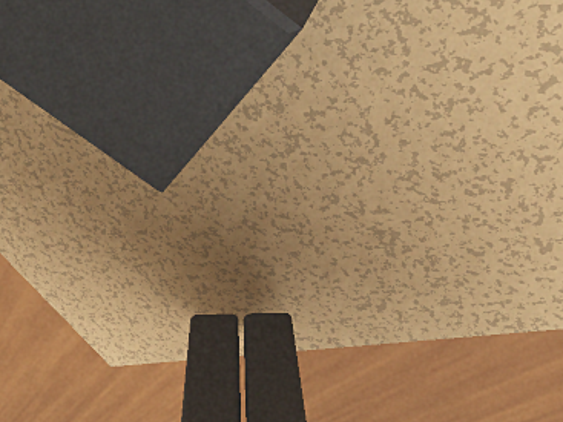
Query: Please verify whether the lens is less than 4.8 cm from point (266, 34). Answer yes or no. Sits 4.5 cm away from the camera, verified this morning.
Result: Yes
